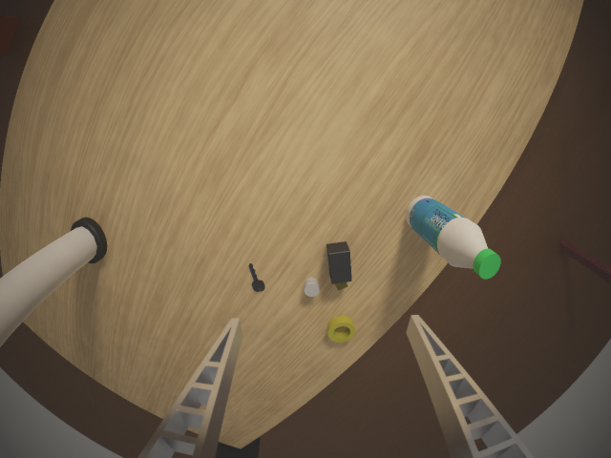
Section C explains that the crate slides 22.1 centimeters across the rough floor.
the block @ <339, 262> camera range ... 39.3 centimeters.
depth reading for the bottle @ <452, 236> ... 27.8 centimeters.
